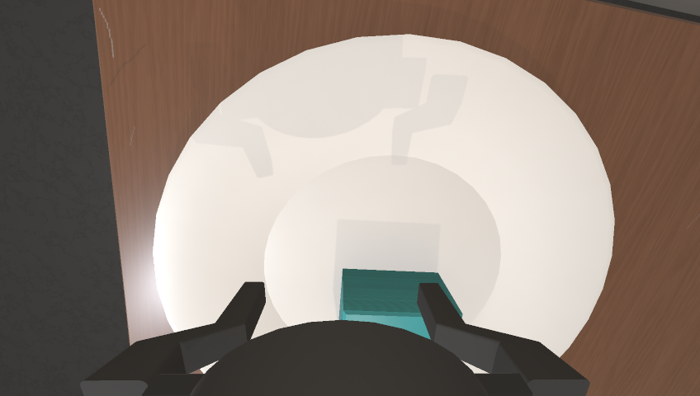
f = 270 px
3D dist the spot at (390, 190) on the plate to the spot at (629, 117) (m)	0.14
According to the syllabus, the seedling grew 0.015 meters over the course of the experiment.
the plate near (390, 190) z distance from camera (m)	0.16
